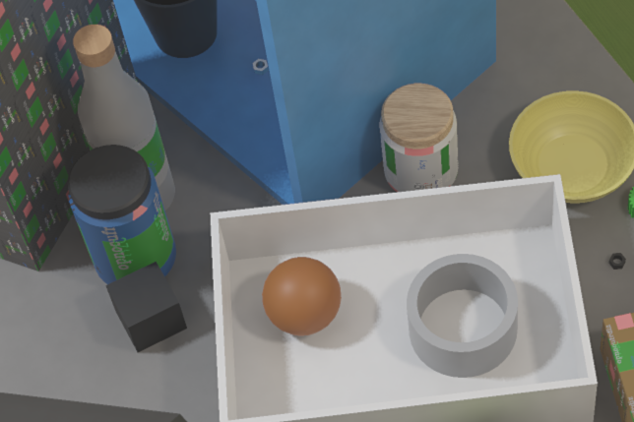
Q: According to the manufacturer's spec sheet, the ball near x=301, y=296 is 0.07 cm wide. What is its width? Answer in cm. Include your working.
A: 0.07 cm can't be right, so I'll go by the picture.
Depth ≈ 146.9 cm
Edge pixels: (262, 296), (341, 296)
Size in the image = 341 - 262 = 79 px
Focal length ≈ 1760 px
Actual size = depth * size in the image / focal length = 146.9 * 79 / 1760 = 6.6 cm
